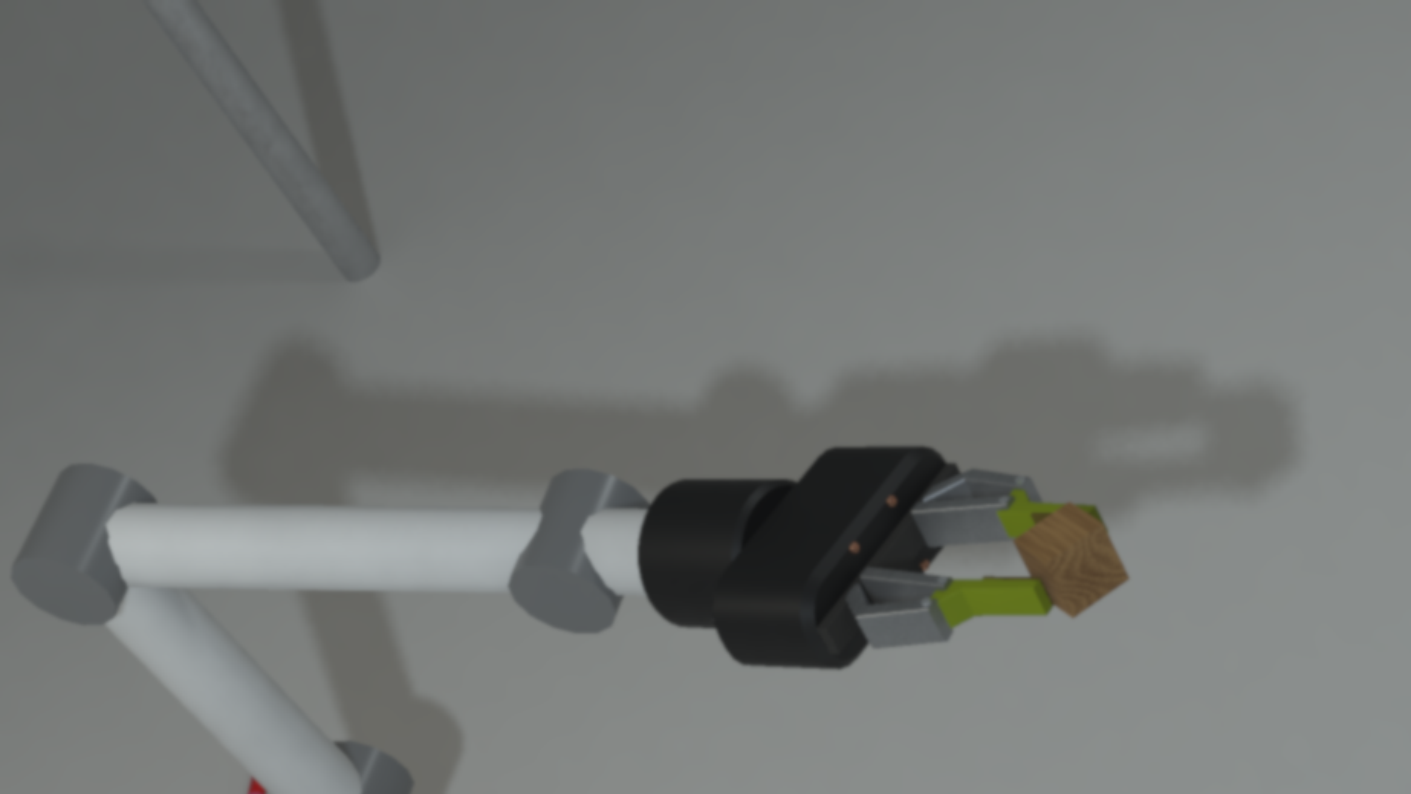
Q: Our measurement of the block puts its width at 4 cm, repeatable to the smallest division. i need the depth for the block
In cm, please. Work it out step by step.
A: Physical size ≈ 4.0 cm, as given
Endpoints: (1042, 579), (1107, 534)
Size in the image = √((1107 - 1042)² + (579 - 534)²) = 79 px
Focal length ≈ 3820 px
Depth = focal length · physical size / size in the image = 3820 · 4.0 / 79 = 193.4 cm
